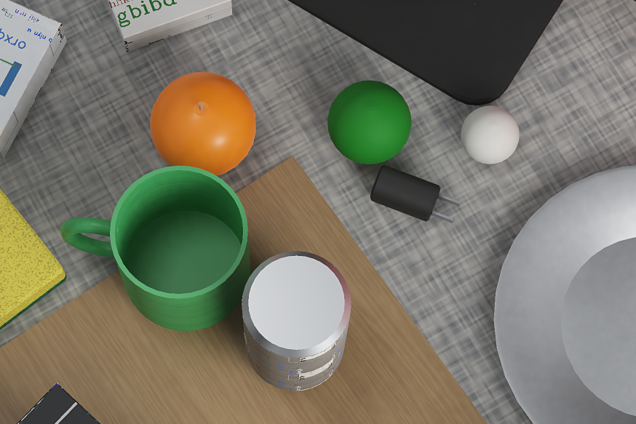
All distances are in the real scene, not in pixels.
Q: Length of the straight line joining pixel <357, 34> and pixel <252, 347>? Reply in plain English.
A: My estimate is 0.258 m.
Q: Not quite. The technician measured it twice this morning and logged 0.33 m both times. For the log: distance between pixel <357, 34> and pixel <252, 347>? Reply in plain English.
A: Using the given value, 0.33 m.
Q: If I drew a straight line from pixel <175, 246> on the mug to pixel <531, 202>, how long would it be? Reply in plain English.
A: It comes to 0.314 m.
